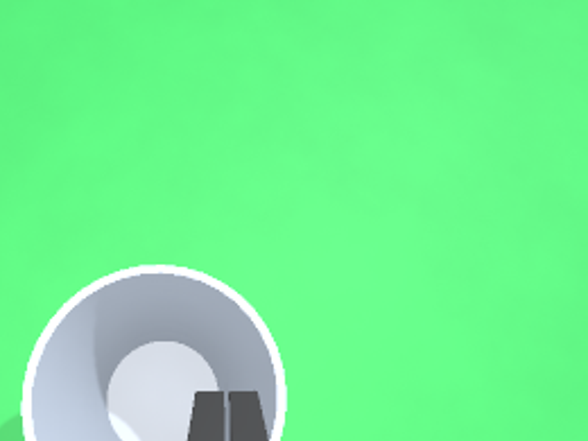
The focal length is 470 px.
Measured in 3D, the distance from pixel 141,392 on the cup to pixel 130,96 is 176 mm.
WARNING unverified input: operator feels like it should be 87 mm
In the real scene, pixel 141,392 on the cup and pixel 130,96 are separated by 176 mm, point to point.
